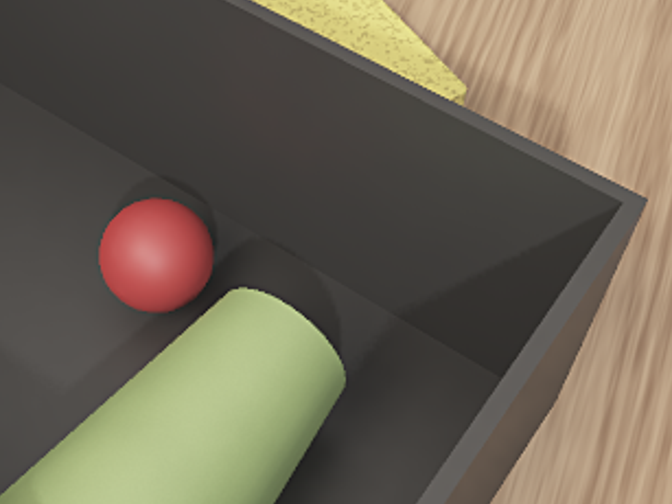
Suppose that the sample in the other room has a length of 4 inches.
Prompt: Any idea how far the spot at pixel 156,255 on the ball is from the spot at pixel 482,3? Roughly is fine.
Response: about 9 inches

